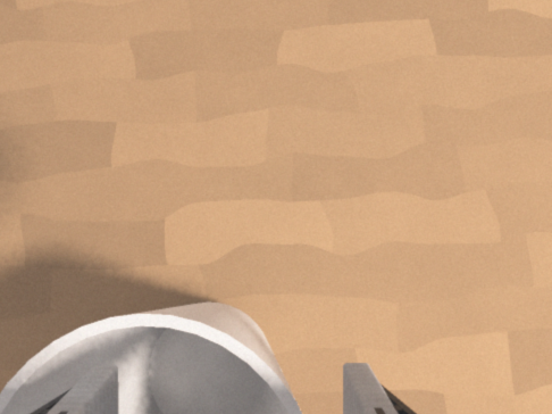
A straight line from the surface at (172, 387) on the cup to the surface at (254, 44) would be 0.175 m long.
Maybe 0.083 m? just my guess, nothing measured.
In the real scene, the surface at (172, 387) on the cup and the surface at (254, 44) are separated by 0.175 m, point to point.
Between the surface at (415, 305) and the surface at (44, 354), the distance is 0.155 m.
